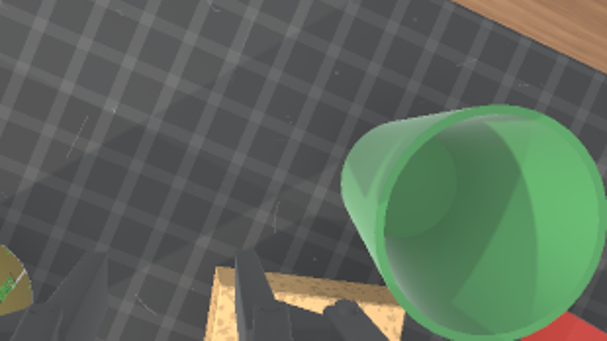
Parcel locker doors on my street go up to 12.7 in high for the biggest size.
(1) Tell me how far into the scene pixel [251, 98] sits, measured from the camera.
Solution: 9.9 in
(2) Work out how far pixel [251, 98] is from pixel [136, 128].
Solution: 2 in
